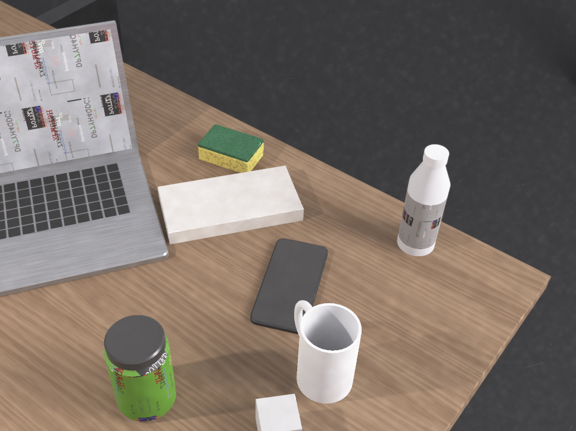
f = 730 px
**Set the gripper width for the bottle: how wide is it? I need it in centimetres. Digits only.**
5

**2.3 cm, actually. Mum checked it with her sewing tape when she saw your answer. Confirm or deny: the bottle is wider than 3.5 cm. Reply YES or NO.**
NO

